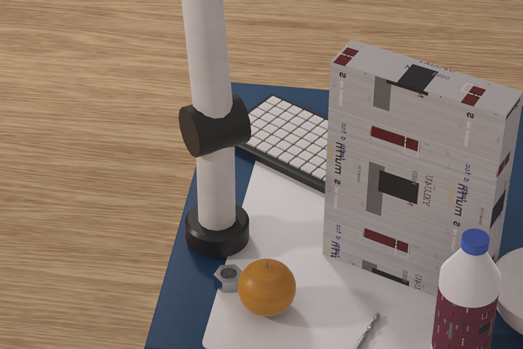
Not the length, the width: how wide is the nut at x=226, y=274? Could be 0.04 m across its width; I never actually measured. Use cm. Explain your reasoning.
Depth ~ 160.1 cm
Endpoints: (213, 278), (238, 278)
Apparent span = 238 - 213 = 25 px
Focal length ~ 1300 px
Actual span = depth * apparent span / focal length = 160.1 * 25 / 1300 = 3.1 cm
